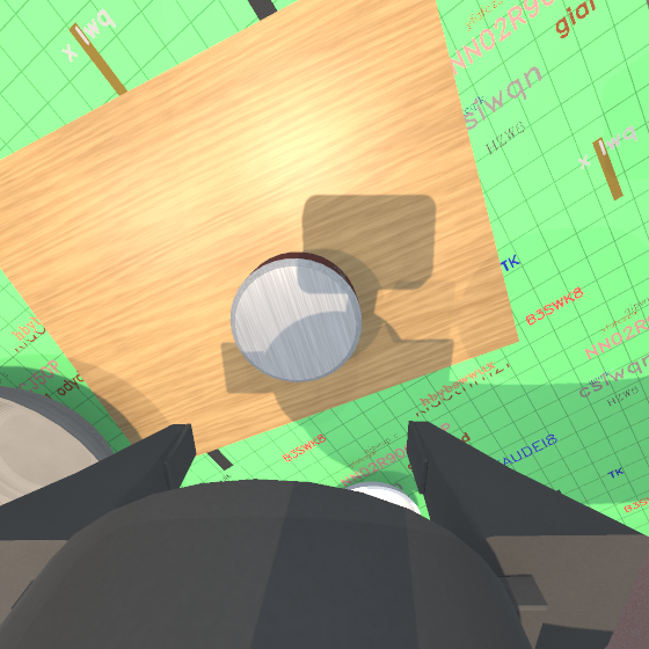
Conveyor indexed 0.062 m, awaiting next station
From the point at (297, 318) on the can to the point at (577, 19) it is 0.232 m.
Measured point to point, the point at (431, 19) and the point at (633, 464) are 0.375 m apart.
